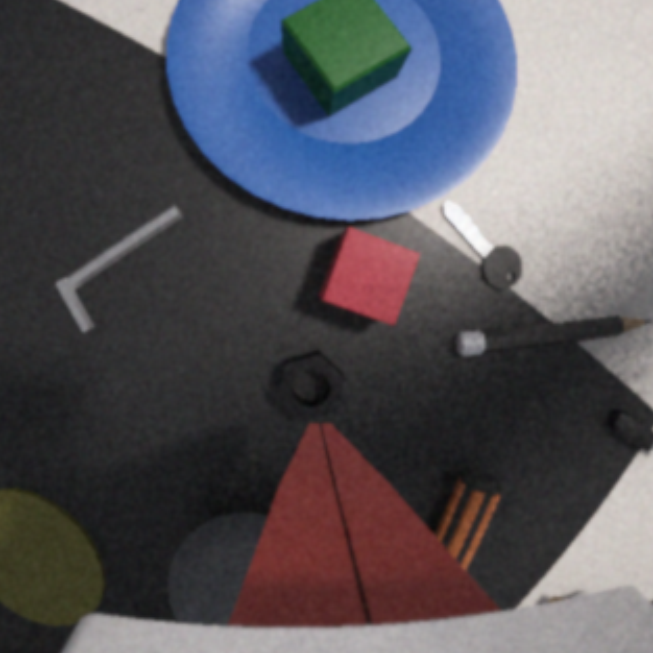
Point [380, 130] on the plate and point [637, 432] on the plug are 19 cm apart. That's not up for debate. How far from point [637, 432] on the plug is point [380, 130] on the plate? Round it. It's 19 cm.
